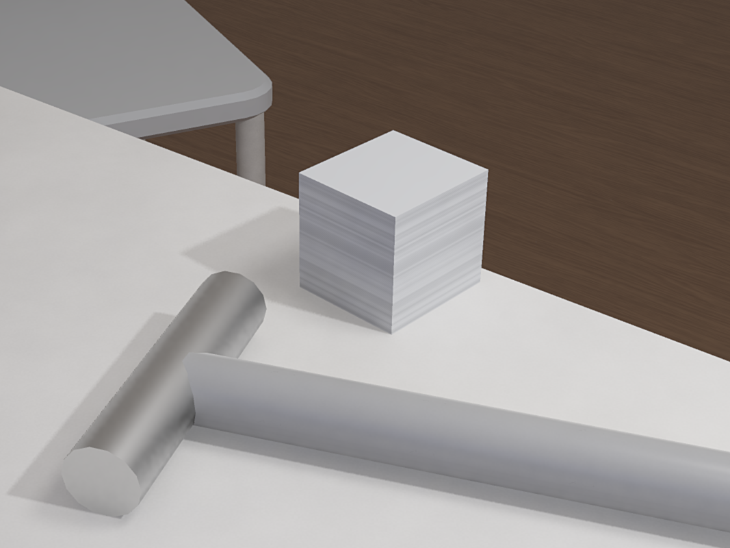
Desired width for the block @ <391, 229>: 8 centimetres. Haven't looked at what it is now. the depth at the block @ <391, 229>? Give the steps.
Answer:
True size: about 7.3 cm
Endpoints: (299, 226), (482, 238)
Size in the image = sqrt((482 - 299)^2 + (238 - 226)^2) = 183 px
Focal length: about 1400 px
Depth = focal length * true size / size in the image = 1400 * 7.3 / 183 = 55.8 cm
